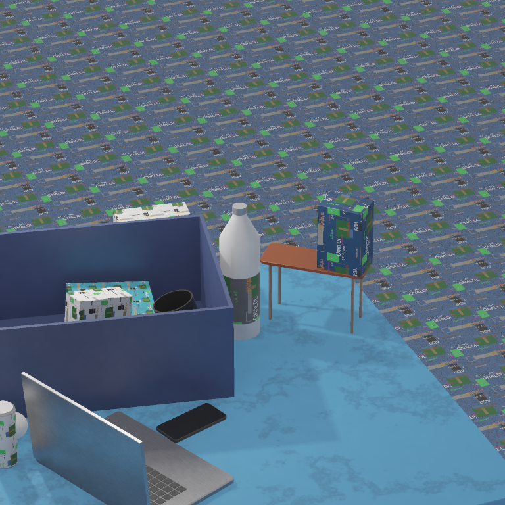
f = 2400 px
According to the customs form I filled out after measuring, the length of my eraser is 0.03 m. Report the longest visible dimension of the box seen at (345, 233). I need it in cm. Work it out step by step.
Depth ≈ 515.6 cm
Endpoints: (344, 273), (346, 195)
Size in pixels = √((346 − 344)² + (273 − 195)²) = 78 px
True size = depth × size in pixels ÷ focal length = 515.6 × 78 ÷ 2400 = 16.8 cm
